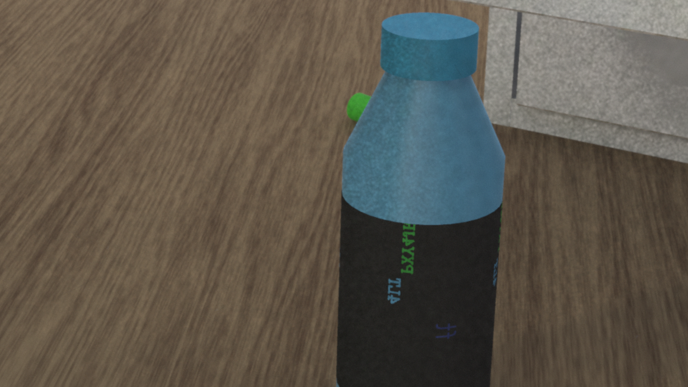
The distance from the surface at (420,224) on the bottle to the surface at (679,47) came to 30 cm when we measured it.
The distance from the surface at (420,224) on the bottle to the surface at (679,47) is 30 cm.
